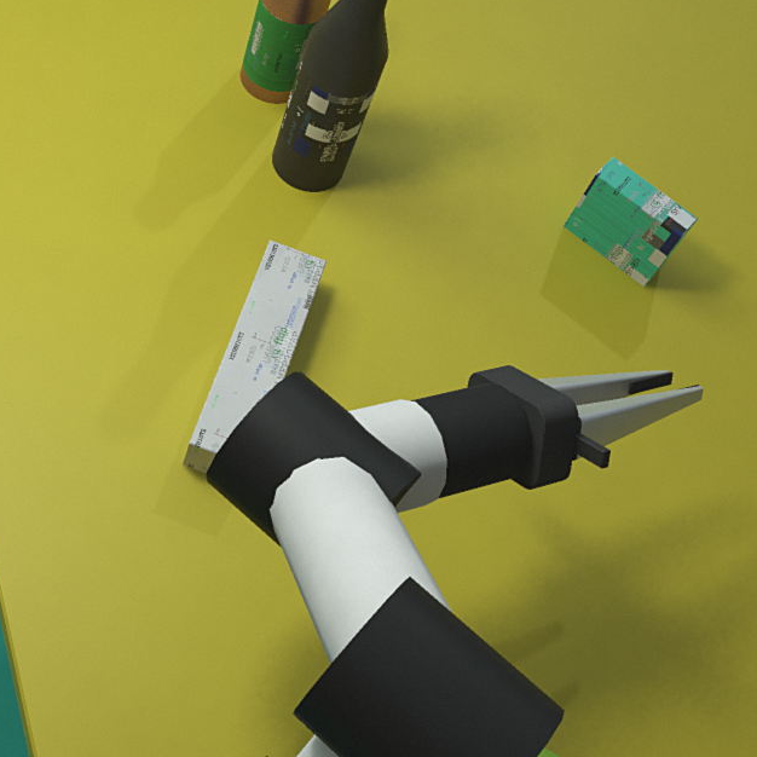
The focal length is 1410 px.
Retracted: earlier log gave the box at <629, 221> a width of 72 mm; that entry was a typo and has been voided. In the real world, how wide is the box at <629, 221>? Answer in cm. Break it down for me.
Depth ≈ 109.9 cm
Edges: (586, 189), (671, 253)
Size in the image = √((671 - 586)² + (253 - 189)²) = 106 px
Physical size = depth × size in the image / focal length = 109.9 × 106 / 1410 = 8.3 cm
